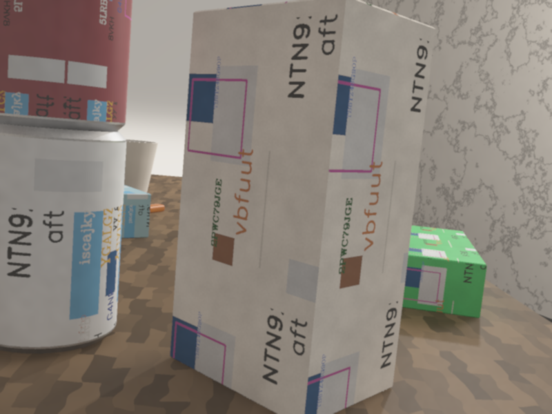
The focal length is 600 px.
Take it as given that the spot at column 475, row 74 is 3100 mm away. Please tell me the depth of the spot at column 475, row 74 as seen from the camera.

3100 mm

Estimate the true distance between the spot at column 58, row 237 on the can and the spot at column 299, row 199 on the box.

96 mm

